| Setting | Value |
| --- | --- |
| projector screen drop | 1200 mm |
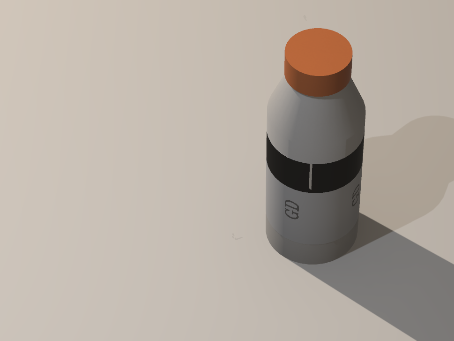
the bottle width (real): 44 mm
